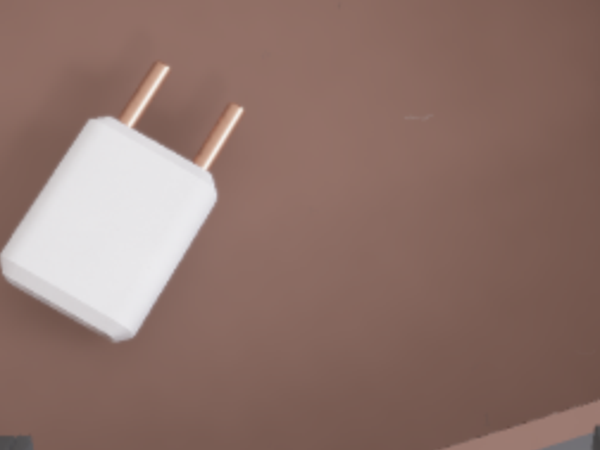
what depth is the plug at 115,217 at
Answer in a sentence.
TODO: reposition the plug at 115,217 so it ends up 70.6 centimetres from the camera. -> The plug at 115,217 has a depth from the camera of 24.4 centimetres.
